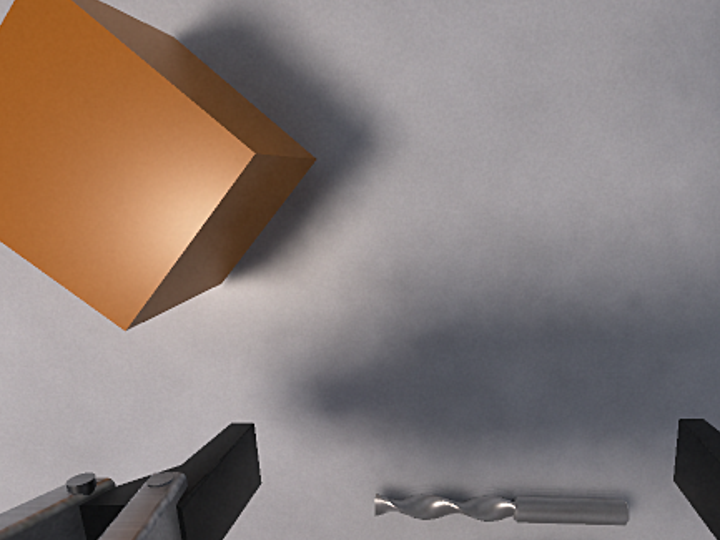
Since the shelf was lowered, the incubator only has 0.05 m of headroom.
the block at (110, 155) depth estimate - 0.11 m
